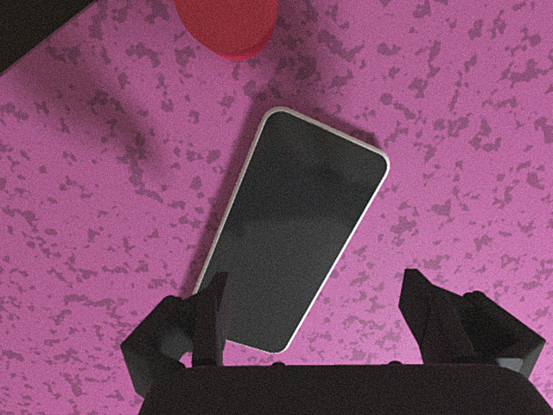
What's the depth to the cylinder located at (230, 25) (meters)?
0.113 metres from the camera.
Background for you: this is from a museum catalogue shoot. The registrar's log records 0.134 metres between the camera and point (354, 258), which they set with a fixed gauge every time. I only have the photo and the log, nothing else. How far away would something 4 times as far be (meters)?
That comes to 0.536 metres.
